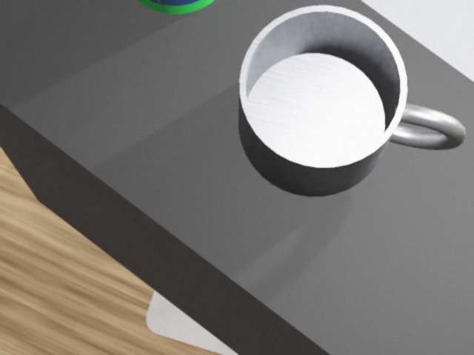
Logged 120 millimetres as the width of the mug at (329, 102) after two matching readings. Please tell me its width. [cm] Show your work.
Real size = 12.0 cm (from the question)
No estimate is needed, so the answer is 12.0 cm.
